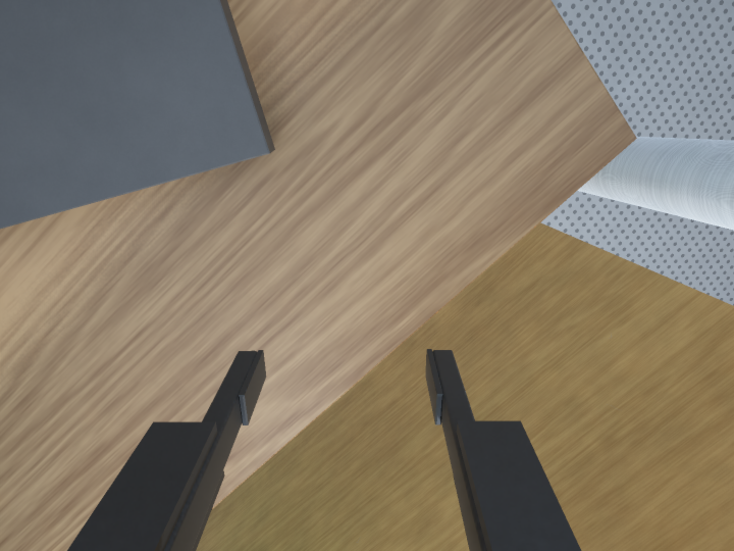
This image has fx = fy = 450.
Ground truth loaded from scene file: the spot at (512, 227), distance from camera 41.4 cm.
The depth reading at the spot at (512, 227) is 41.4 cm.
